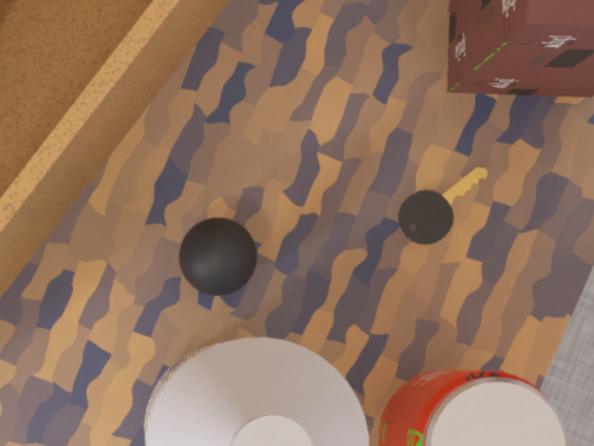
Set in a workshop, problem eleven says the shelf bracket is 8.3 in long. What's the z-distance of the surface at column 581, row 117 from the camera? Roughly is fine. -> 41 in.
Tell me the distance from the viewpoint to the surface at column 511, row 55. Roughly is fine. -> 35 in.
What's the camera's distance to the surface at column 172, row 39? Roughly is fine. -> 35 in.
